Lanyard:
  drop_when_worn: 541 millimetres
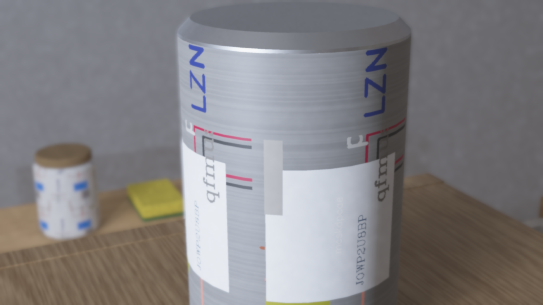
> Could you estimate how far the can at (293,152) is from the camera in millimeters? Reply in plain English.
211 millimetres.
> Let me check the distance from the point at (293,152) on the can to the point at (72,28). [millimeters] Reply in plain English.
The distance is about 2232 millimetres.
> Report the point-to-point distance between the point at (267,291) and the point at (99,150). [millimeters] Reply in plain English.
I'd say 2317 millimetres.
